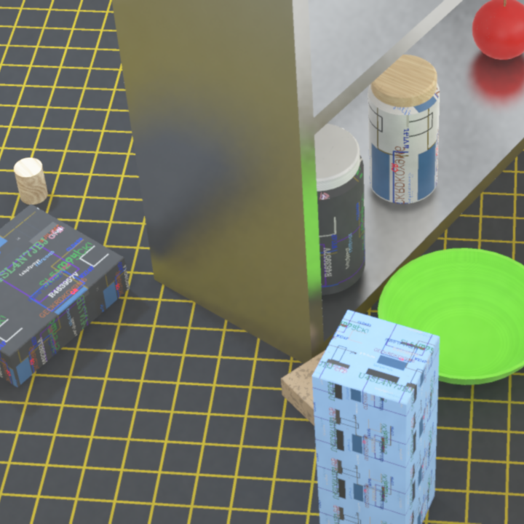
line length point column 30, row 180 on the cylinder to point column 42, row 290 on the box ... 16 centimetres.
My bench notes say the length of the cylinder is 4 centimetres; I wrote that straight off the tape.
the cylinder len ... 4 centimetres.
